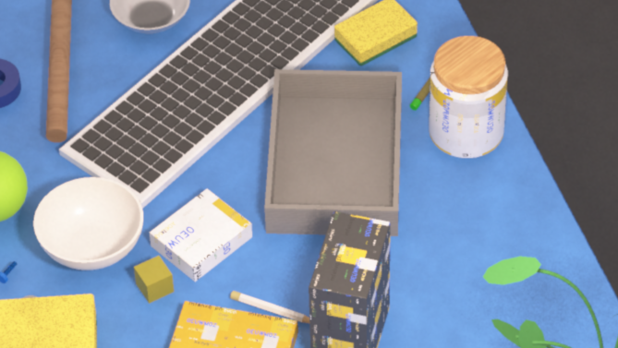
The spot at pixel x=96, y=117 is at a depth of 2.78 metres.
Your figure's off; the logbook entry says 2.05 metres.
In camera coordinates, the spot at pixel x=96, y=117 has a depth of 2.05 metres.
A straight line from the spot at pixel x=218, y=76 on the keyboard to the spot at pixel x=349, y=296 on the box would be 0.35 metres long.
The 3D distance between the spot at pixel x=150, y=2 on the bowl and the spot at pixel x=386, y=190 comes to 0.31 metres.
